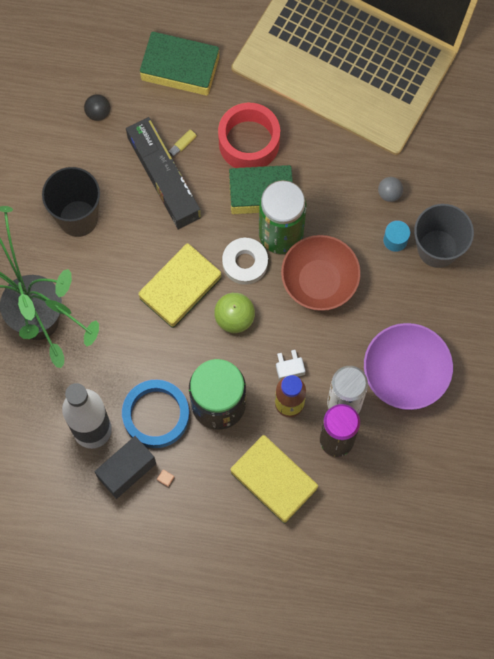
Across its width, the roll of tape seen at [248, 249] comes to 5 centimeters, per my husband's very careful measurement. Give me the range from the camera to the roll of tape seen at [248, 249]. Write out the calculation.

True size ≈ 5.0 cm (as stated)
Edges: (222, 261), (267, 261)
Apparent size = 267 - 222 = 45 px
Focal length ≈ 1520 px
Distance = focal length · true size / apparent size = 1520 · 5.0 / 45 = 168.9 cm
